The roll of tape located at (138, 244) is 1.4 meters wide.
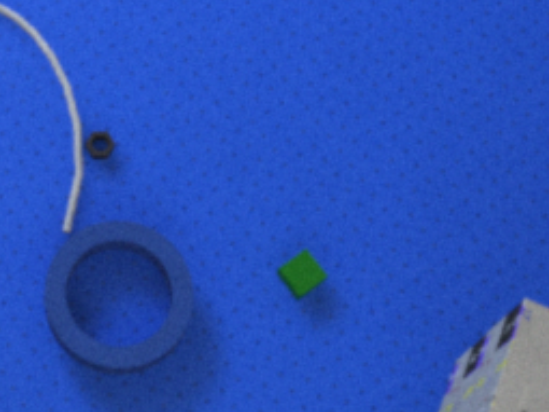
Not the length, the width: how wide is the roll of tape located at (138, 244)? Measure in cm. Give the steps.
1.4 meters can't be right, so I'll go by the picture.
Depth ≈ 116.8 cm
Edges: (46, 297), (192, 297)
Apparent size = 192 − 46 = 146 px
Focal length ≈ 1650 px
Actual size = depth × apparent size ÷ focal length = 116.8 × 146 ÷ 1650 = 10.3 cm
